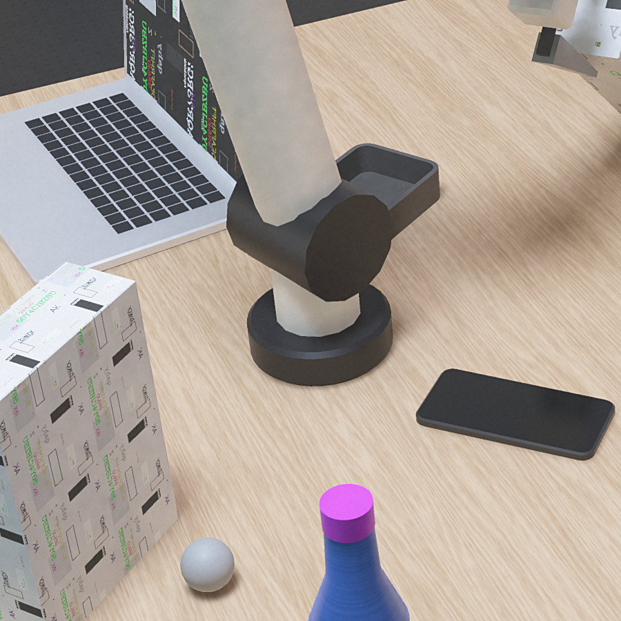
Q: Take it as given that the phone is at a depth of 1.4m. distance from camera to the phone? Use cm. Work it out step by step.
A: Distance = 140.0 cm (as stated)
So the depth is 140.0 cm.
